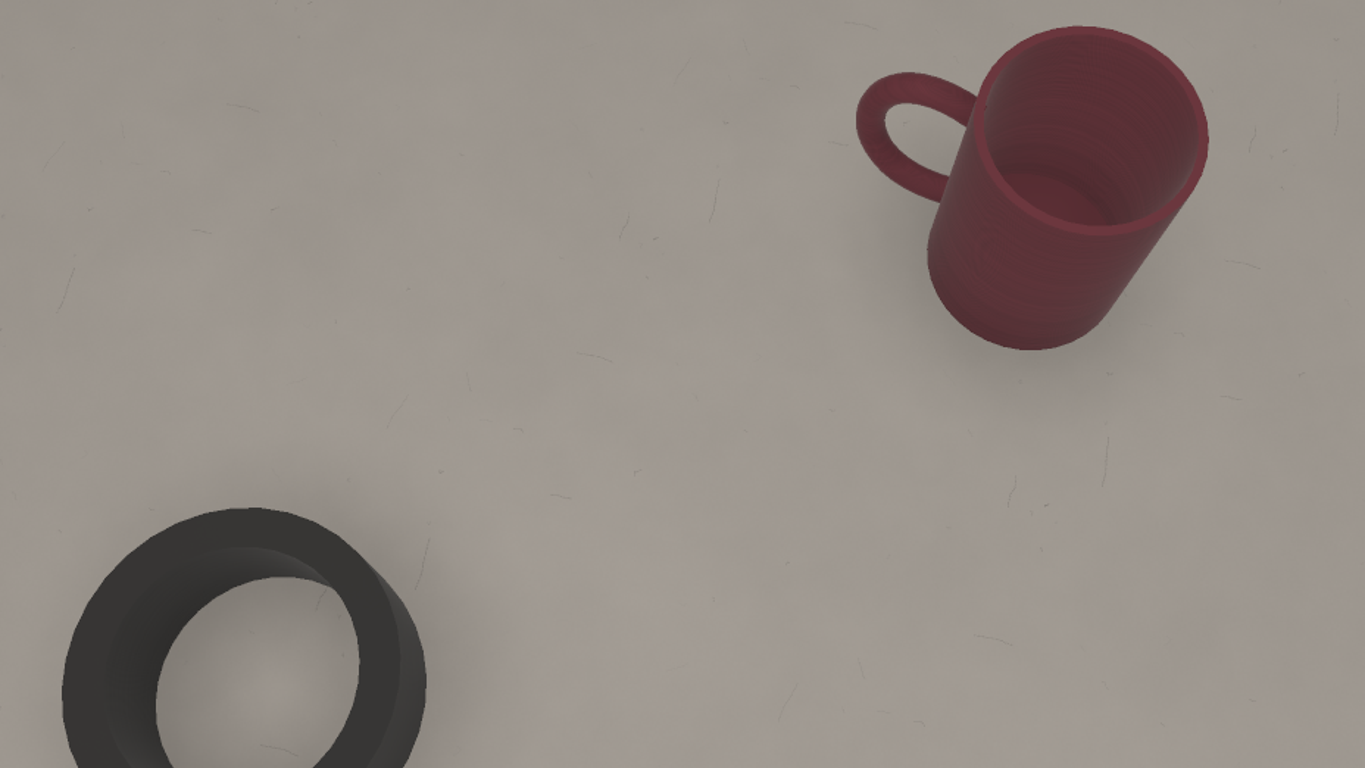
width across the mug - 10.1 cm
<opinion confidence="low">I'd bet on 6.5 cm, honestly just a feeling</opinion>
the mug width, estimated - 10.1 cm
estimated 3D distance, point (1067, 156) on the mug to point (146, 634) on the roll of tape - 34.8 cm
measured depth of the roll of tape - 49.3 cm
